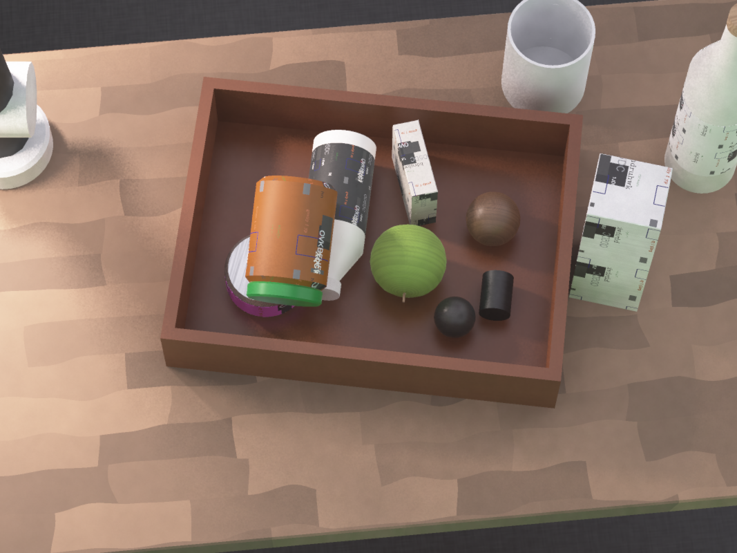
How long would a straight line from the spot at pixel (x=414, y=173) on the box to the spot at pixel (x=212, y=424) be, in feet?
1.1 ft
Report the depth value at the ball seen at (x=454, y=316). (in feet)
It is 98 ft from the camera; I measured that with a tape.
That 98 ft doesn't fit this picture. I'd estimate 7.3 ft.
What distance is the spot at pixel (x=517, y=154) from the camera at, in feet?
7.7 ft
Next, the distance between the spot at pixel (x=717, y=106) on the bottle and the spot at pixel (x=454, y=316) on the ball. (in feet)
1.1 ft
